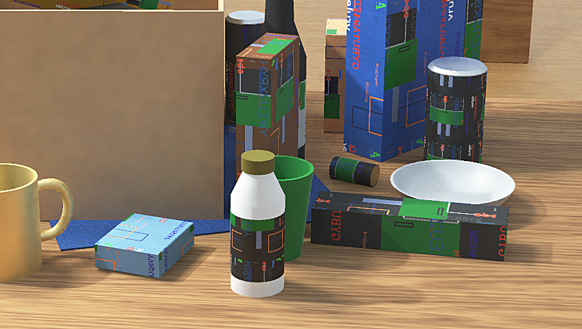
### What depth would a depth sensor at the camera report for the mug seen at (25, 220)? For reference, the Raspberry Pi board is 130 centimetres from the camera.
approx. 128 centimetres

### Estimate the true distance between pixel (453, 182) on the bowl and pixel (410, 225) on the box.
approx. 18 centimetres

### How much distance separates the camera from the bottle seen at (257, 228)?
approx. 124 centimetres

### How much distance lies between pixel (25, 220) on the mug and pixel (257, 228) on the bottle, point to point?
approx. 22 centimetres

